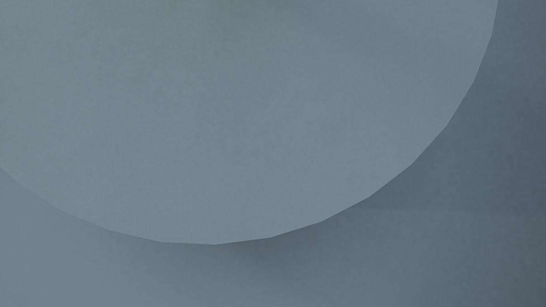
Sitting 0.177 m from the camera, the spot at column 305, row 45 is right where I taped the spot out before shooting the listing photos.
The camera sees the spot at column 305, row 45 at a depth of 0.177 m.
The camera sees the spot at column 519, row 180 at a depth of 0.297 m.
